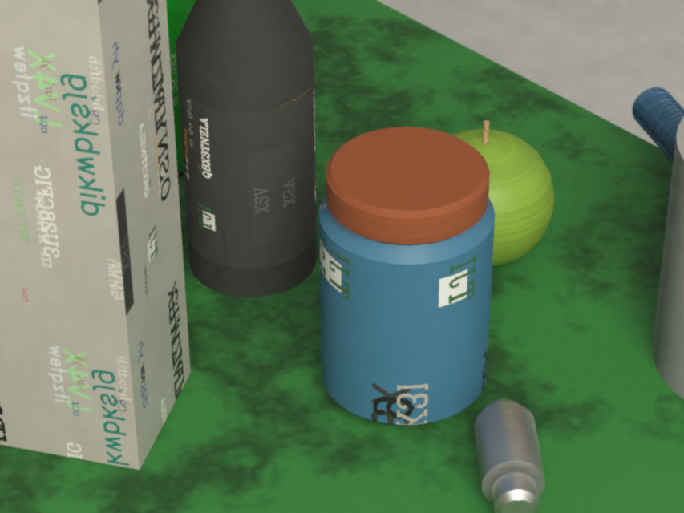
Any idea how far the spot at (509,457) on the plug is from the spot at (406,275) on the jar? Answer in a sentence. The distance is about 7.5 cm.
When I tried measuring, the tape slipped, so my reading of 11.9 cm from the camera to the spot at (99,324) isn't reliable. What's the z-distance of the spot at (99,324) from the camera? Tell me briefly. 67.3 cm, roughly.
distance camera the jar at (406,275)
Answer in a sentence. I'd say 68 cm.
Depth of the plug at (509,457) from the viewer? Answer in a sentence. The camera is 68.1 cm from the plug at (509,457).
